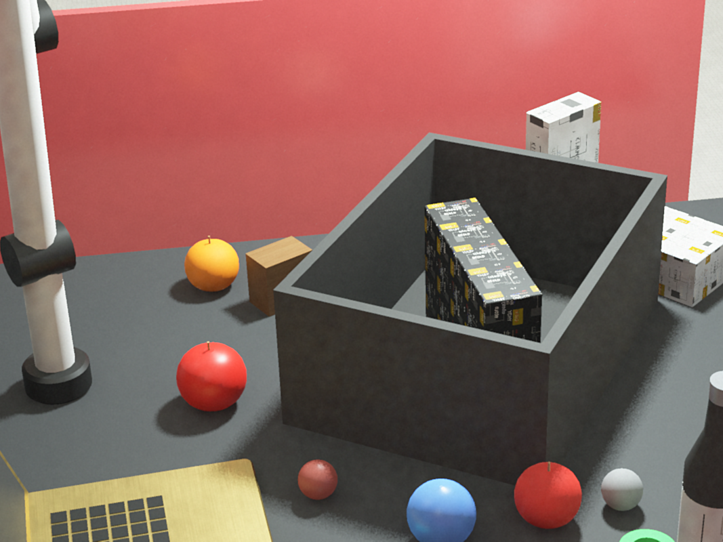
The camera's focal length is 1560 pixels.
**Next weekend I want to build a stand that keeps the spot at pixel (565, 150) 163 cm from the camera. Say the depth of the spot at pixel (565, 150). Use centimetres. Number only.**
193

